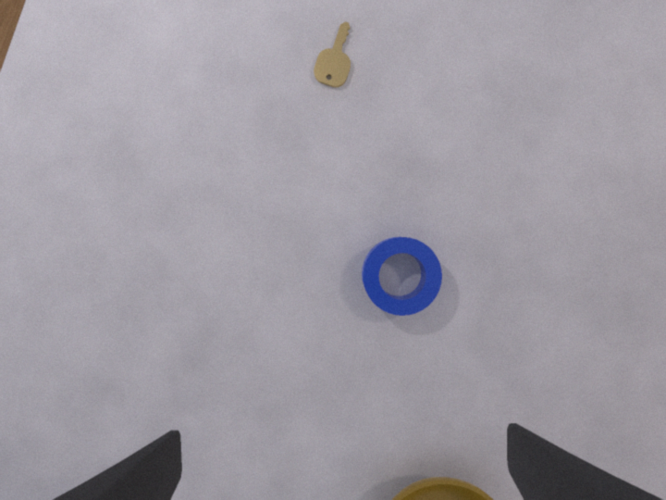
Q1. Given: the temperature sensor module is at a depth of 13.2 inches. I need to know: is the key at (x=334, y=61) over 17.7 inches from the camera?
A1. no

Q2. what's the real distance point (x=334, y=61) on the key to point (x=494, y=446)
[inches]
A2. I'd say 11.8 inches.

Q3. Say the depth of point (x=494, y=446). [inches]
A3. It's about 12.6 inches away.

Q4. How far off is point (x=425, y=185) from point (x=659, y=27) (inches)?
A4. I'd say 7.7 inches.

